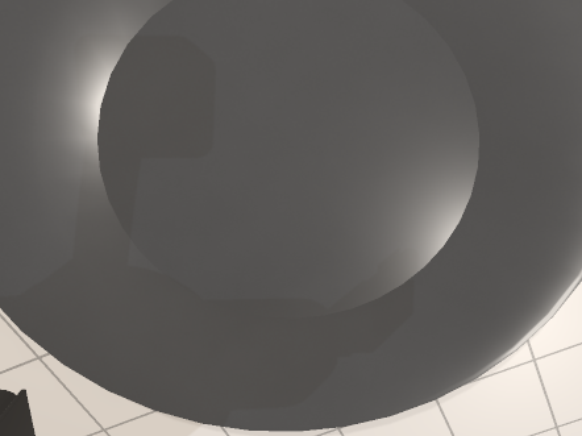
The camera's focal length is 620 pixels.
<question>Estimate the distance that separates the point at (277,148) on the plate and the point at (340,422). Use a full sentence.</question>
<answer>In the real scene, the point at (277,148) on the plate and the point at (340,422) are separated by 11.4 cm, point to point.</answer>
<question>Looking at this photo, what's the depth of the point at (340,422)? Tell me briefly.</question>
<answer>The depth of the point at (340,422) is 24.4 cm.</answer>
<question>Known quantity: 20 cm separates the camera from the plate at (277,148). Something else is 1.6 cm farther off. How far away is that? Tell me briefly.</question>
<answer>That would be 21.6 cm.</answer>
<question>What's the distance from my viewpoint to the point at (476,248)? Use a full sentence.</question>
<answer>In camera coordinates, the point at (476,248) has a depth of 21.4 cm.</answer>
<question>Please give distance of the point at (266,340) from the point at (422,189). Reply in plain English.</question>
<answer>Straight-line distance, the point at (266,340) to the point at (422,189): 8.1 cm.</answer>
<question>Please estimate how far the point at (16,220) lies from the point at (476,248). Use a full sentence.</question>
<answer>The distance from the point at (16,220) to the point at (476,248) is 15.1 cm.</answer>
